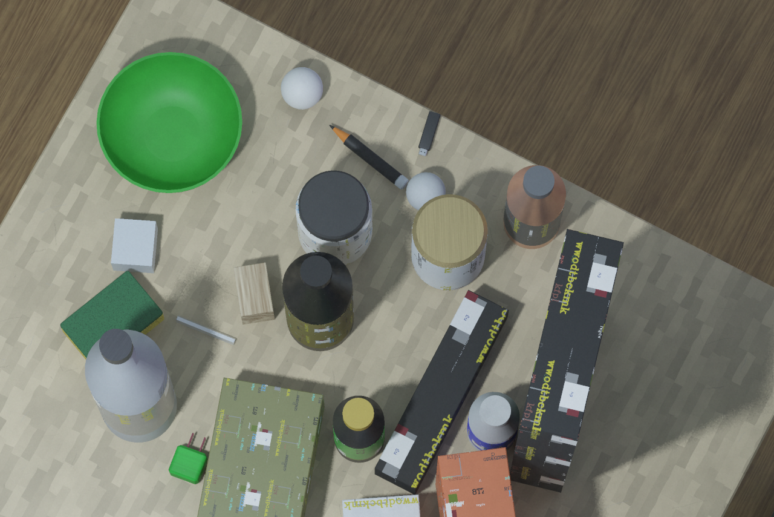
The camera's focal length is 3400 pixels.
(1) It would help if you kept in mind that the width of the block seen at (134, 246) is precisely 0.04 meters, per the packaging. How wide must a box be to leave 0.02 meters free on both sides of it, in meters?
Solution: 0.08 meters
